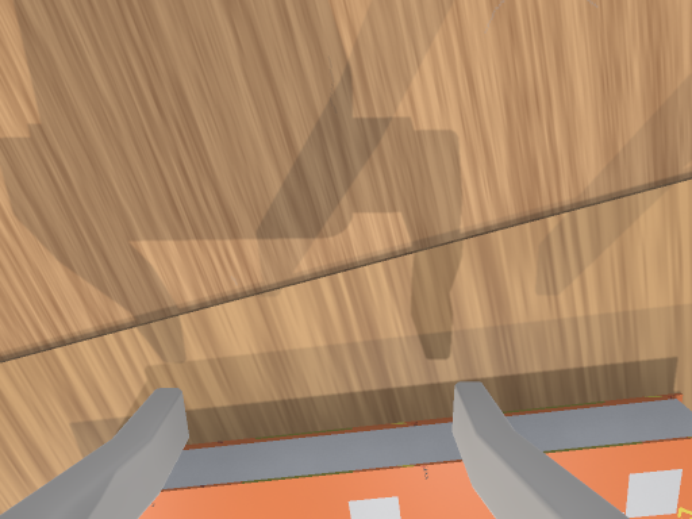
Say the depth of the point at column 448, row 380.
151 mm, roughly.
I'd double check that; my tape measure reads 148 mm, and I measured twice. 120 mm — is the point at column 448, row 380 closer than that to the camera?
no
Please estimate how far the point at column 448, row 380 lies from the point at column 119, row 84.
I get 140 mm.
